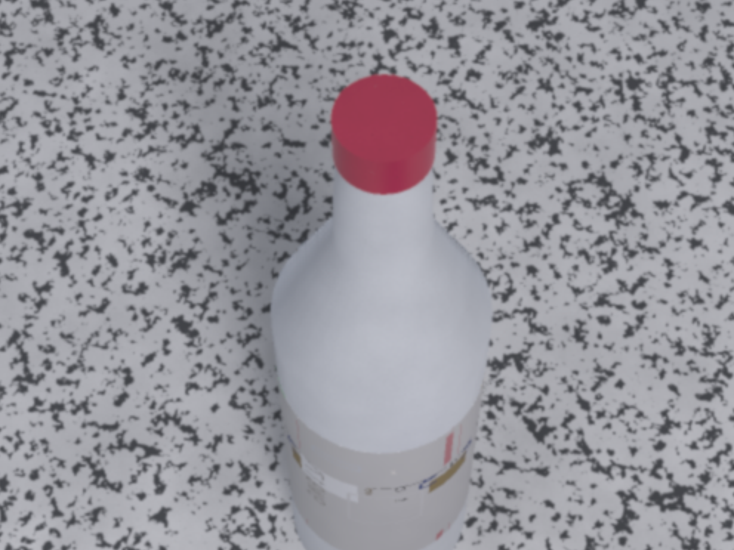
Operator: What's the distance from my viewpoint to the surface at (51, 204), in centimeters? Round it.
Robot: 80
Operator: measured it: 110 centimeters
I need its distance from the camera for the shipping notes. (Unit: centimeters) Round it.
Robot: 110
